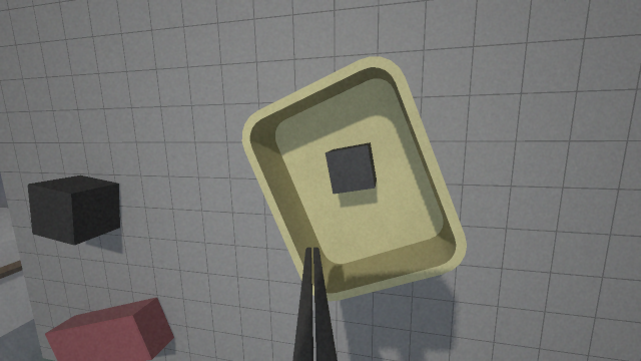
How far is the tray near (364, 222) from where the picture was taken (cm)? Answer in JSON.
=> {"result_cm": 16.7}
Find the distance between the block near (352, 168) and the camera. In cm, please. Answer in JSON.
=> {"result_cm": 14.1}
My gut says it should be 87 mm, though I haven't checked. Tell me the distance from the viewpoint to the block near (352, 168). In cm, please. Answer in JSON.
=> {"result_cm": 14.1}
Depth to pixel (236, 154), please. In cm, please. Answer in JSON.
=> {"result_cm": 18}
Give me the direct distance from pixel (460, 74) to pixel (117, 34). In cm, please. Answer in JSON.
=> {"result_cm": 20.6}
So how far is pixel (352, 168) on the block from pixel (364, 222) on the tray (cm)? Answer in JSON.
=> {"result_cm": 4}
